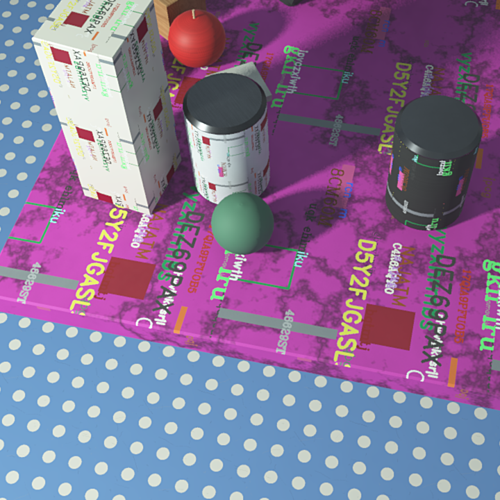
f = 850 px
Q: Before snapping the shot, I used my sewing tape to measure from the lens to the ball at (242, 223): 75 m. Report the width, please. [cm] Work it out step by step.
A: 75 m can't be right, so I'll go by the picture.
Depth ≈ 75.4 cm
Edge pixels: (211, 223), (273, 223)
Size in the image = 273 − 211 = 62 px
Physical size = depth × size in the image / focal length = 75.4 × 62 / 850 = 5.5 cm
